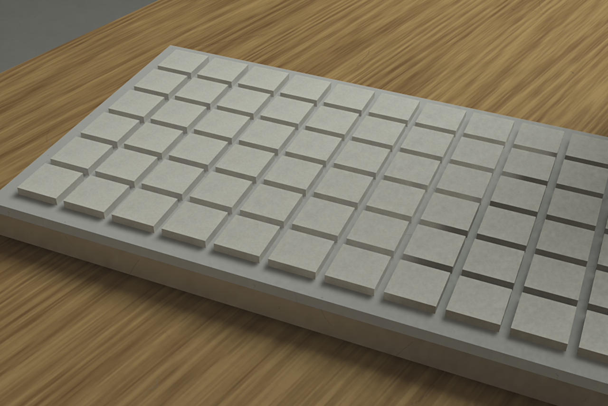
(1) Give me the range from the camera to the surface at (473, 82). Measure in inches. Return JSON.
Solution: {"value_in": 15.5}
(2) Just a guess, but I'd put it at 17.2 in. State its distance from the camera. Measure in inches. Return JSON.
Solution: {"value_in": 15.5}
